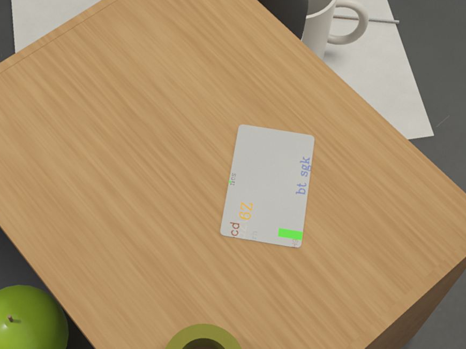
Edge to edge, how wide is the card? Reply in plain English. The card has a width of 54 mm.
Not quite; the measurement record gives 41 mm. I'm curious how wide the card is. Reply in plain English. The card has a width of 41 mm.
